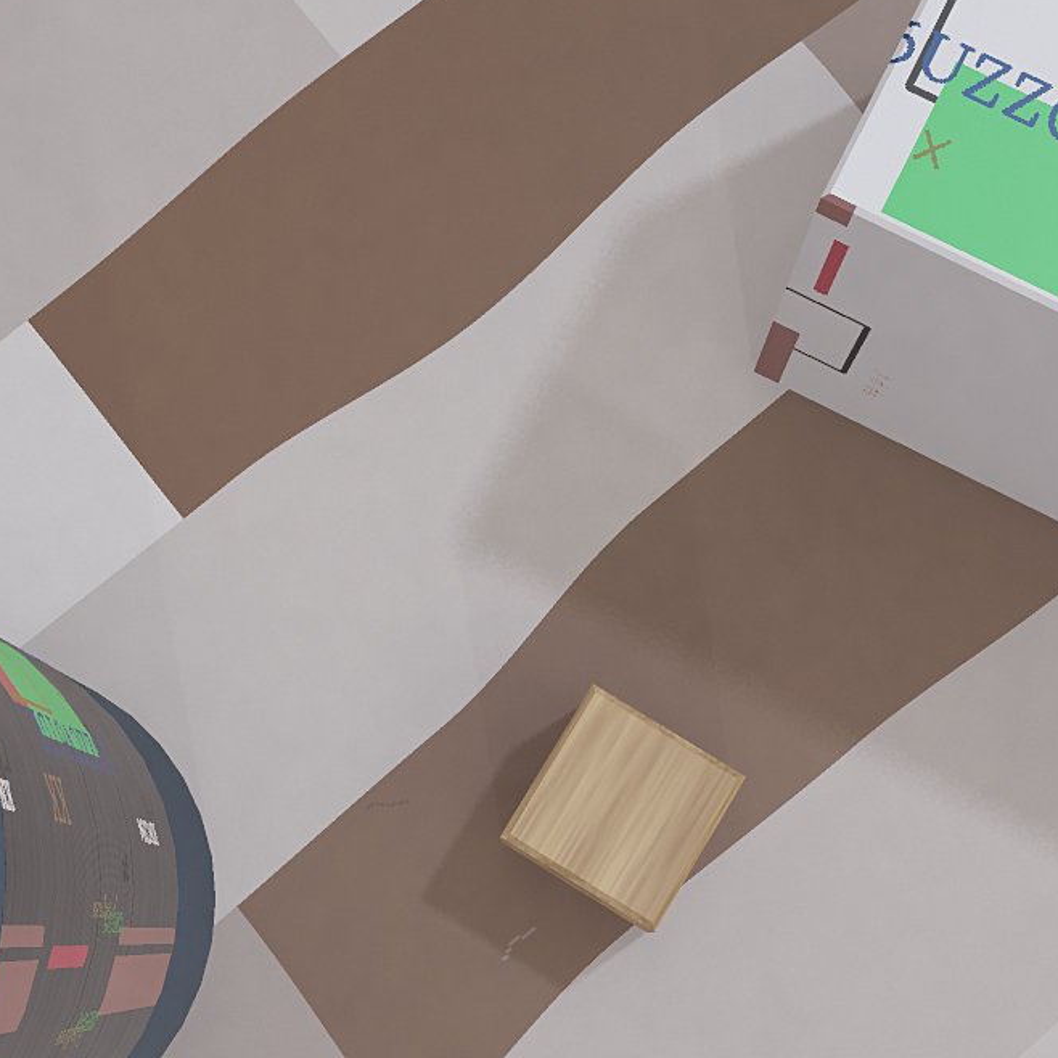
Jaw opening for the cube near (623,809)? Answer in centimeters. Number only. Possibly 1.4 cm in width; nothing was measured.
2.6
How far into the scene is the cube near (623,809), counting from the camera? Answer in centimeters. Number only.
34.7
